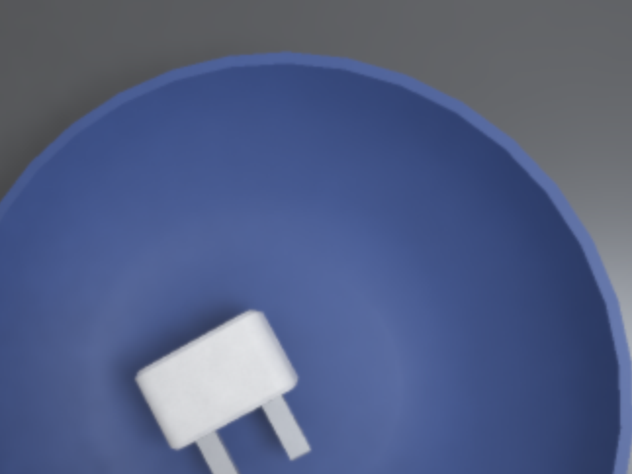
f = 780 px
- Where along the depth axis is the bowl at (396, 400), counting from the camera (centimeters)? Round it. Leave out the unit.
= 23
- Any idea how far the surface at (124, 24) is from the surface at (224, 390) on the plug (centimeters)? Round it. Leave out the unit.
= 12
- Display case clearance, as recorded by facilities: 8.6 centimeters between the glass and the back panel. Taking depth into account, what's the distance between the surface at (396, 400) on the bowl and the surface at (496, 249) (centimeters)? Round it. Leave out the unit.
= 5
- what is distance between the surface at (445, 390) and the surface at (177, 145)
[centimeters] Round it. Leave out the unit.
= 11
